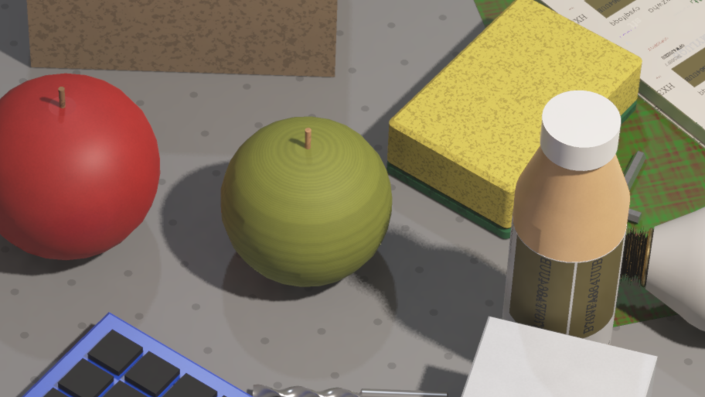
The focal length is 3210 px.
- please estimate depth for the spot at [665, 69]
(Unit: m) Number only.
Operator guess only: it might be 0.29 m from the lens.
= 1.43
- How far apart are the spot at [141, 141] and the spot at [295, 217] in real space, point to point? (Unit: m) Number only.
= 0.07
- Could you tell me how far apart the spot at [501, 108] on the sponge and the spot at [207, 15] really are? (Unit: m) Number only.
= 0.14
